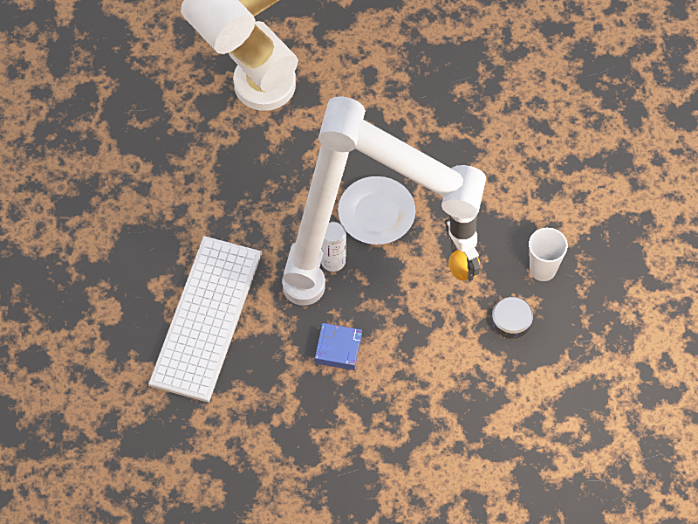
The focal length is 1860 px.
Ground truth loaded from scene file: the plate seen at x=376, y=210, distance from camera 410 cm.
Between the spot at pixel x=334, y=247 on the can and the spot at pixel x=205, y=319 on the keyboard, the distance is 32 cm.
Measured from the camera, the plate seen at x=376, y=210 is 410 cm away.
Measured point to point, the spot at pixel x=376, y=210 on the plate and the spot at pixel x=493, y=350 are 42 cm apart.
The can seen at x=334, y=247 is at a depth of 393 cm.
